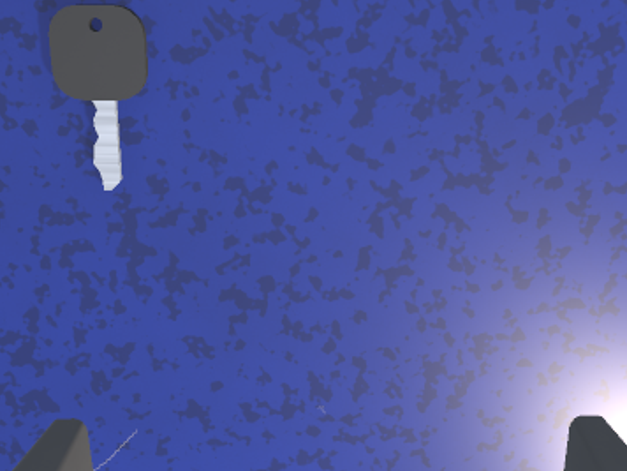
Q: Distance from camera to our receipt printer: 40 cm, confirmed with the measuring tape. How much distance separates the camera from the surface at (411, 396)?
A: 25.8 cm
